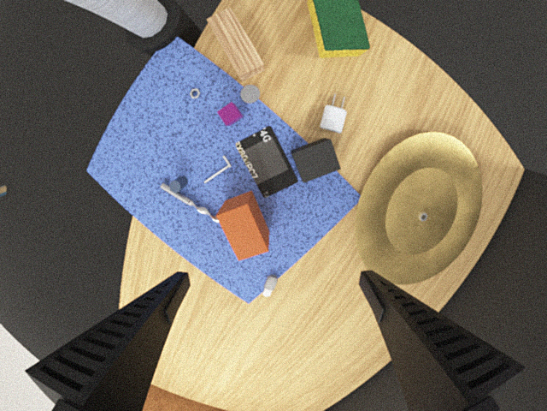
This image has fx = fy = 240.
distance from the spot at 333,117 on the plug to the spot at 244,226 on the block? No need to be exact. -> About 0.17 m
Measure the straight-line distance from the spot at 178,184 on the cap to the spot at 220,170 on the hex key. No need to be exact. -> About 0.06 m
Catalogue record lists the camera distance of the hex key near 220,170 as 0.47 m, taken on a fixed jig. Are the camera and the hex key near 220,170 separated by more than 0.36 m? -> Yes
